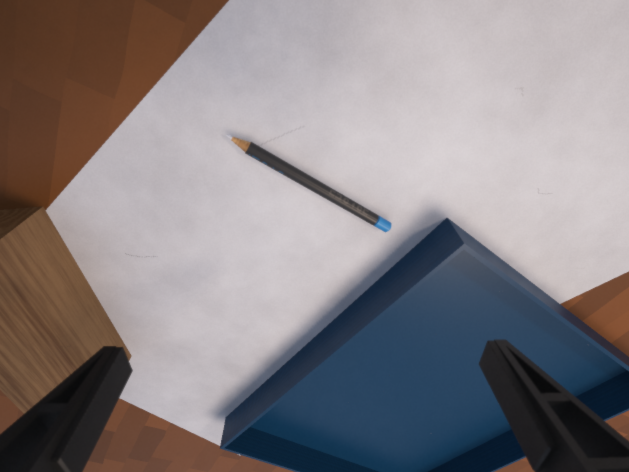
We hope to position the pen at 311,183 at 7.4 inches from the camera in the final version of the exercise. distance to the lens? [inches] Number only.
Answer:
8
